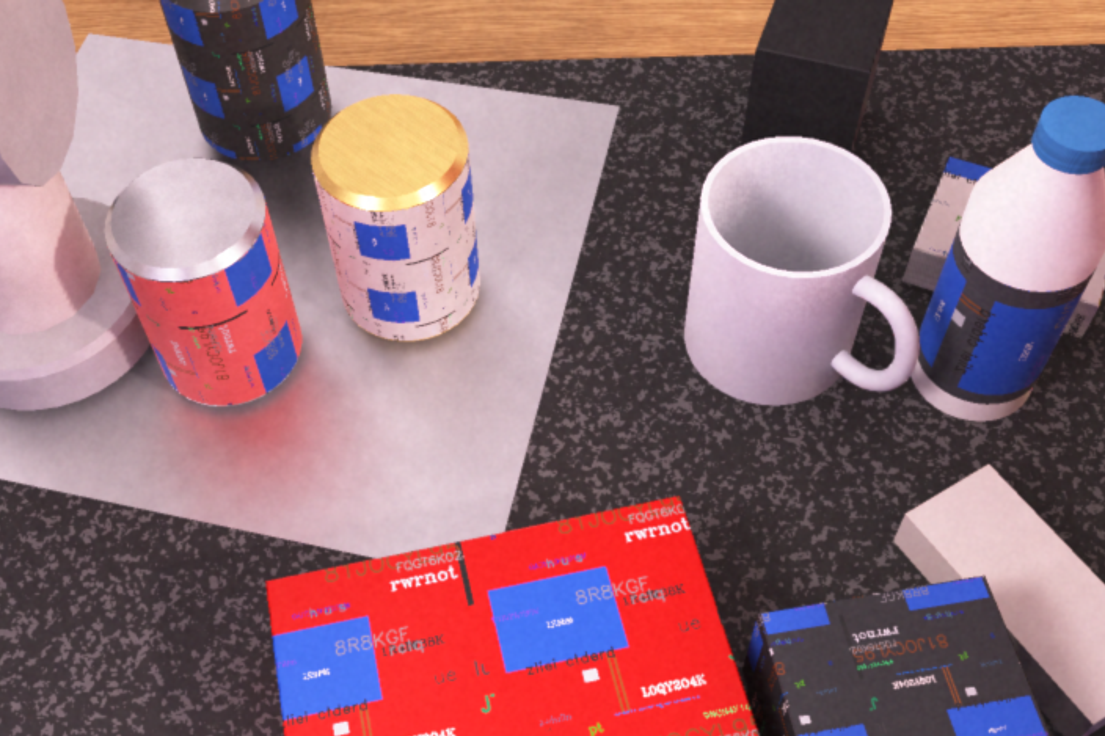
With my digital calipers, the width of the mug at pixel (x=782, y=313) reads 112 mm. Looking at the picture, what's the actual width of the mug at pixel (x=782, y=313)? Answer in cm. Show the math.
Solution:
Actual size = 11.2 cm (as stated)
There's nothing to calculate: the width is 11.2 cm.
